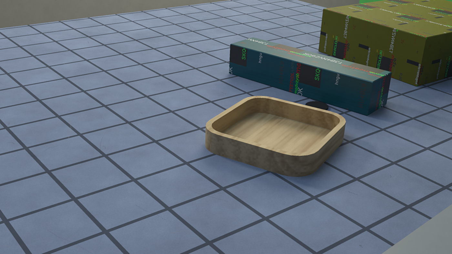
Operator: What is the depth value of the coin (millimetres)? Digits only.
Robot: 586
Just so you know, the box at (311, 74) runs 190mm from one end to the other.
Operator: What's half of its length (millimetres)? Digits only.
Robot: 95
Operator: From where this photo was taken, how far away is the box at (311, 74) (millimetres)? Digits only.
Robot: 594
